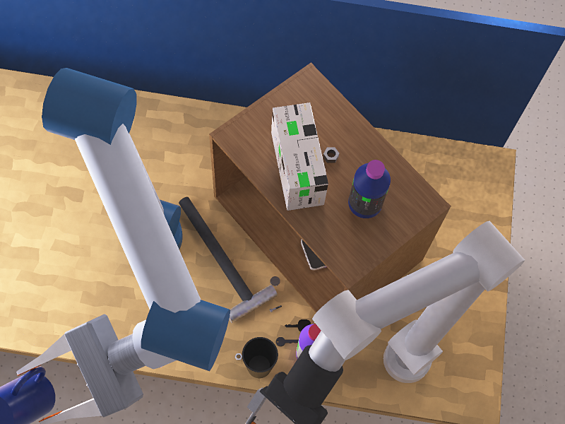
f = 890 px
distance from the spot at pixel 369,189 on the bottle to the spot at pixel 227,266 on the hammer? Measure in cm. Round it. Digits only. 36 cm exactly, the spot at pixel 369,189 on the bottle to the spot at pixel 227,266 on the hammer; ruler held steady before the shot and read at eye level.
36
